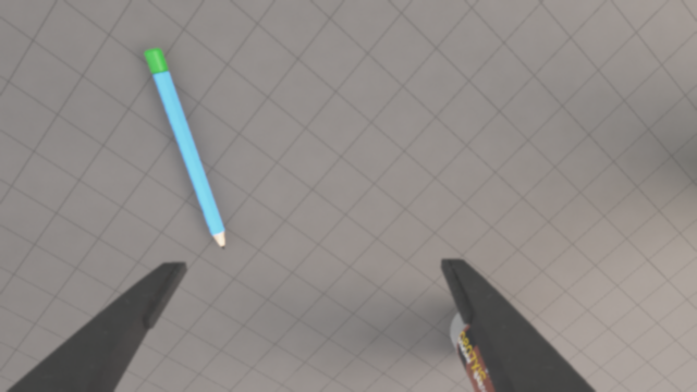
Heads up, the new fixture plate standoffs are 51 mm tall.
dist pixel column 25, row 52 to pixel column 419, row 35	194 mm
